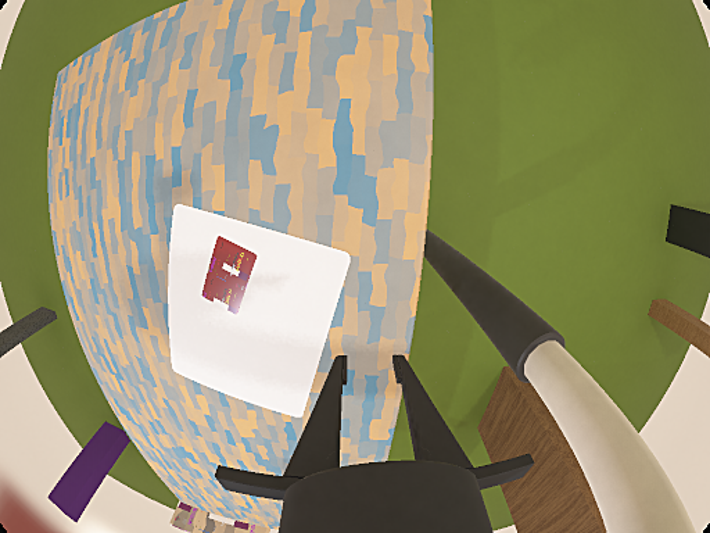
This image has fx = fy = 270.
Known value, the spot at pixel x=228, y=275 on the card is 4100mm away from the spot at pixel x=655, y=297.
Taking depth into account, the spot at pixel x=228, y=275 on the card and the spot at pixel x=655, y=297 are 4100mm apart.
